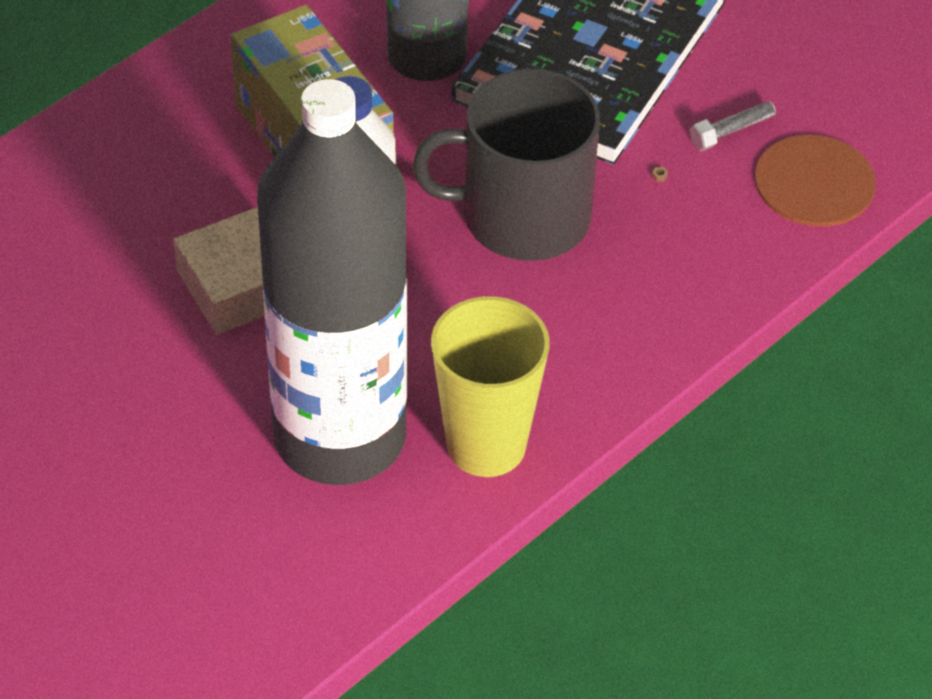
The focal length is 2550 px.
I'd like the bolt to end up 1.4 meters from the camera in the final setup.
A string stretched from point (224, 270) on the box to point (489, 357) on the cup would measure 0.2 meters.
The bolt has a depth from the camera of 1.8 meters.
